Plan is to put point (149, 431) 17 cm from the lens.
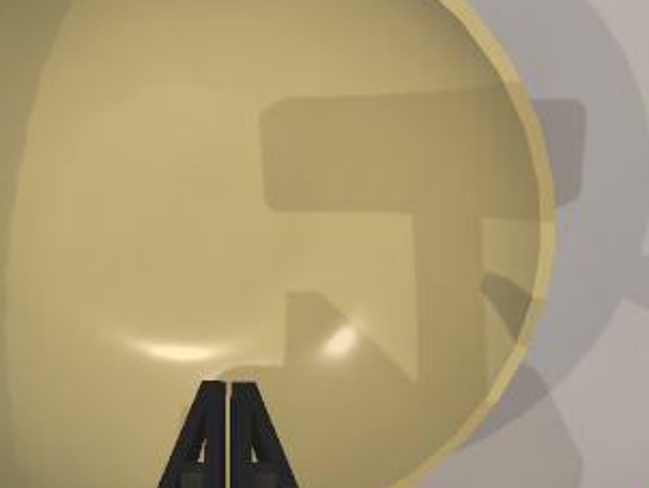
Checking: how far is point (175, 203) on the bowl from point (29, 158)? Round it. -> In the real scene, point (175, 203) on the bowl and point (29, 158) are separated by 4 cm, point to point.
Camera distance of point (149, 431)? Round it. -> Relative to the camera, point (149, 431) sits at a depth of 22 cm.
